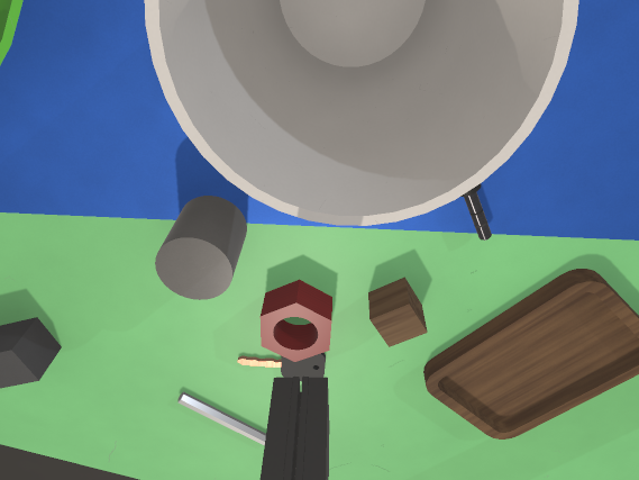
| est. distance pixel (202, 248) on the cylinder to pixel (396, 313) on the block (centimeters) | 10 |
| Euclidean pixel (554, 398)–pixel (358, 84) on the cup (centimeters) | 24 |
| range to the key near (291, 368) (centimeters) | 31 |
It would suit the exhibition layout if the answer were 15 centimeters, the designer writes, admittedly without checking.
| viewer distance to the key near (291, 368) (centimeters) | 31 |
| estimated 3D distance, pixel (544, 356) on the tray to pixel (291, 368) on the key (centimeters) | 15 |
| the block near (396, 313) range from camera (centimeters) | 25 |
